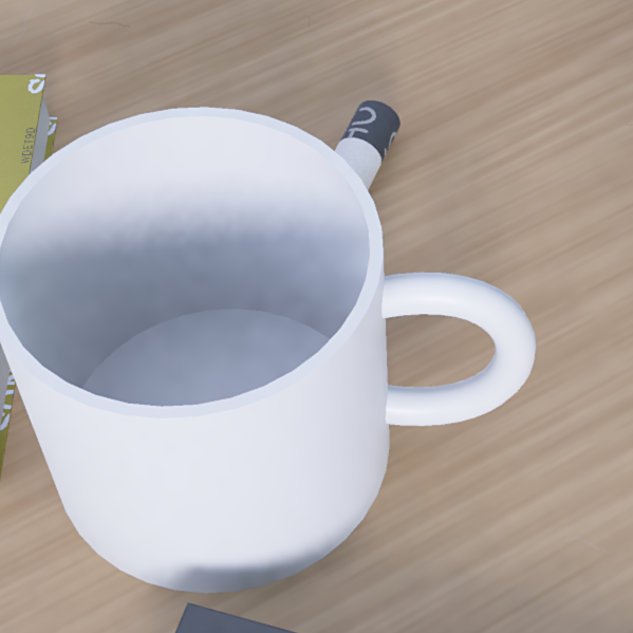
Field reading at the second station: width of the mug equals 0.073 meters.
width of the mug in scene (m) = 0.073
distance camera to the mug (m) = 0.315
